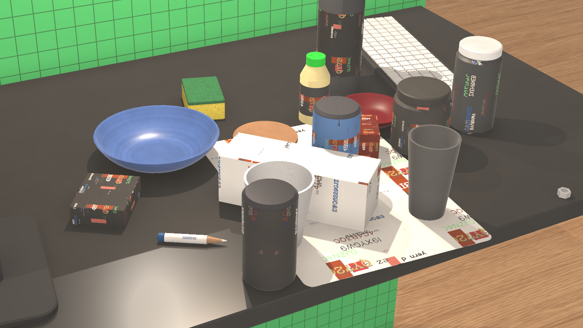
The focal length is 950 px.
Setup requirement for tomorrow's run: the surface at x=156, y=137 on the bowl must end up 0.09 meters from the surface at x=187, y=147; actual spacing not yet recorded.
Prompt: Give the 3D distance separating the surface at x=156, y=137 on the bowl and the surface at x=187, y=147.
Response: 0.06 meters

